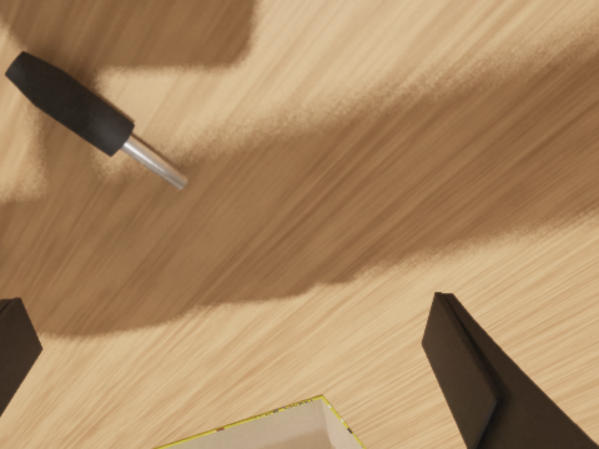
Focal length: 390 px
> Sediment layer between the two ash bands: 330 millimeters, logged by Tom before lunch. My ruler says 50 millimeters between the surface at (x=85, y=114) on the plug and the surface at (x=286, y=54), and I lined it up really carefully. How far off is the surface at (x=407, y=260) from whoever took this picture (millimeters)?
153 millimeters
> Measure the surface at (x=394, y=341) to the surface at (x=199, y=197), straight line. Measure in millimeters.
122 millimeters
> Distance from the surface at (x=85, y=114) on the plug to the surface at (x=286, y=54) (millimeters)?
50 millimeters
